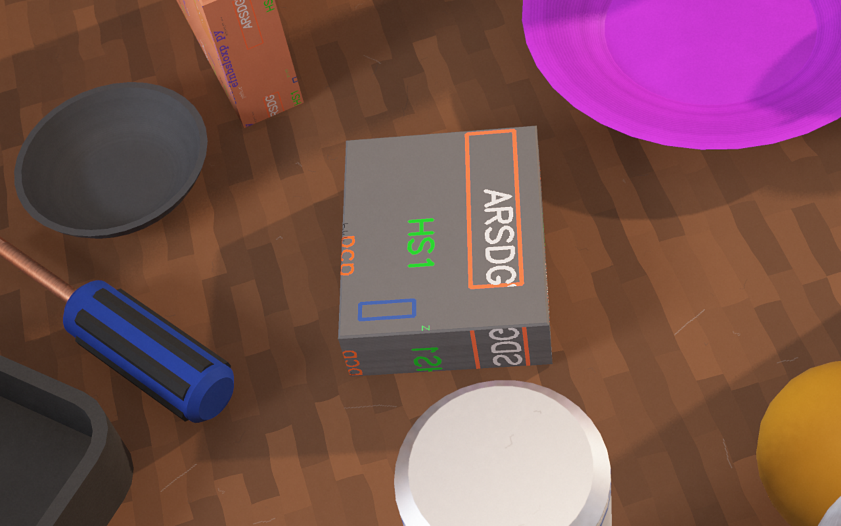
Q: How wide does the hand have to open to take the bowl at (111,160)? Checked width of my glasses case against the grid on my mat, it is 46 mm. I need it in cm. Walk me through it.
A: Depth ≈ 56.0 cm
Edge pixels: (17, 195), (205, 127)
Apparent span = √((205 − 17)² + (195 − 127)²) = 200 px
Focal length ≈ 1390 px
Actual span = depth × apparent span / focal length = 56.0 × 200 / 1390 = 8.1 cm
